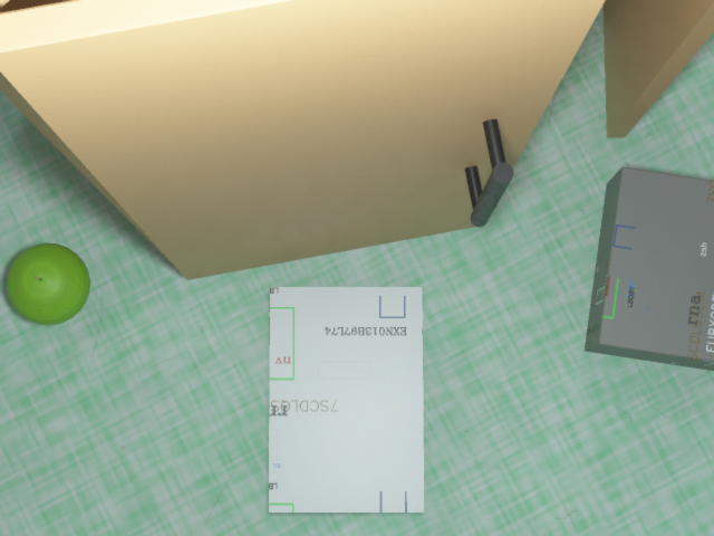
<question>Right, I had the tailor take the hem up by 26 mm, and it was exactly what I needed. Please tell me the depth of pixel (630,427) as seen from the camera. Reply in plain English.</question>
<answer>Measured from the camera, pixel (630,427) is 1149 mm away.</answer>
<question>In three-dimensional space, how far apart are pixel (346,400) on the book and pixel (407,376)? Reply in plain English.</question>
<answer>As the crow flies, pixel (346,400) on the book to pixel (407,376) is 50 mm.</answer>
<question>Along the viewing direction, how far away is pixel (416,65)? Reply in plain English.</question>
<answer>Pixel (416,65) is at a depth of 642 mm.</answer>
